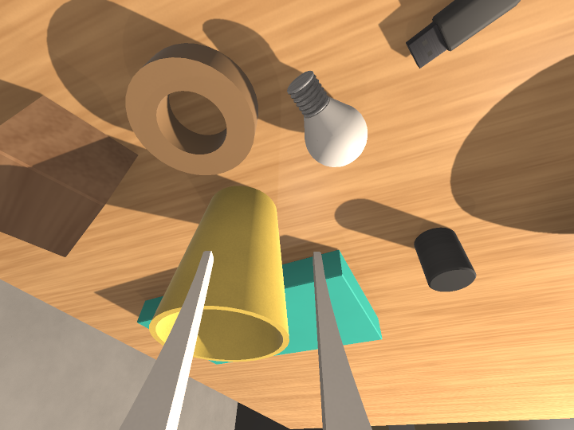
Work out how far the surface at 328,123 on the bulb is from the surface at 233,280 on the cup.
0.08 metres
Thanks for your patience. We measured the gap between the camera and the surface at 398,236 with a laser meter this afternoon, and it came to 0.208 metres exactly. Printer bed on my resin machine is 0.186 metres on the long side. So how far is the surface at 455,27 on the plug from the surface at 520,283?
0.234 metres
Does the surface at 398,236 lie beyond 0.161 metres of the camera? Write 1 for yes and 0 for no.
1
